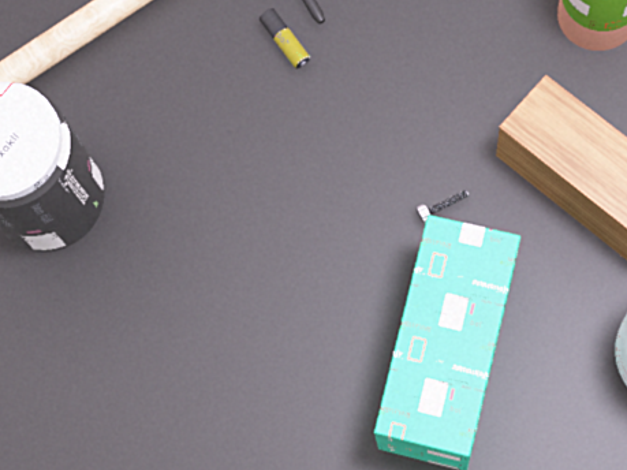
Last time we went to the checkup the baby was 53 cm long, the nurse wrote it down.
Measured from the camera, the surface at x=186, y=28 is 129 cm away.
